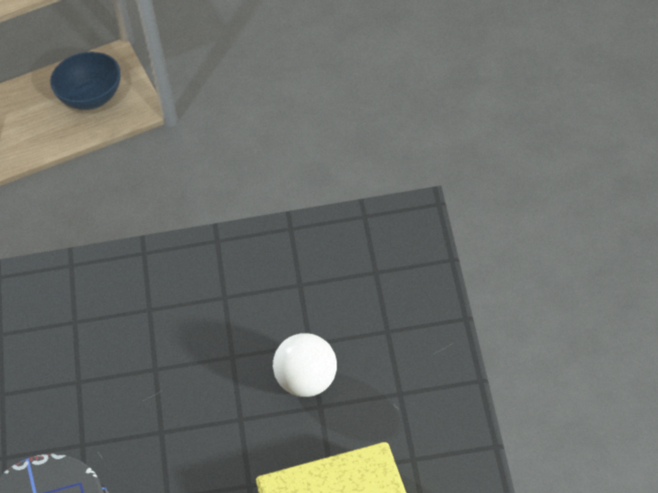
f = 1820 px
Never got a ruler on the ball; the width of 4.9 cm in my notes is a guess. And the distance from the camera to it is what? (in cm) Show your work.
Physical size ≈ 4.1 cm
Edges: (273, 364), (335, 364)
Size in the image = 335 - 273 = 62 px
Distance from the camera = focal length · physical size / size in the image = 1820 · 4.1 / 62 = 120.4 cm
